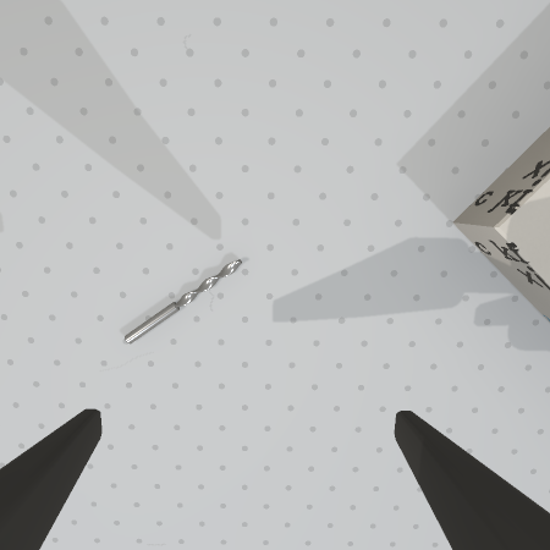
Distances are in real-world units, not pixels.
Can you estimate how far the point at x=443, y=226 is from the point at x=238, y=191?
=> approximately 7.4 cm
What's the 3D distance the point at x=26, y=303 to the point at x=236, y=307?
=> approximately 8 cm
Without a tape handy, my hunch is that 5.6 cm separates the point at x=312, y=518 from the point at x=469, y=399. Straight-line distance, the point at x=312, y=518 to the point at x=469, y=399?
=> approximately 8.3 cm
